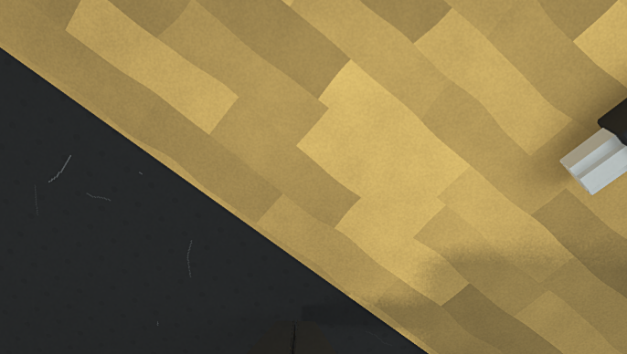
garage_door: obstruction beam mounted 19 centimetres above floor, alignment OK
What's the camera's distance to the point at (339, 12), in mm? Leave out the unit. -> 127
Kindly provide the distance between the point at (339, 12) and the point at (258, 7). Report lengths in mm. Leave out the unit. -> 23
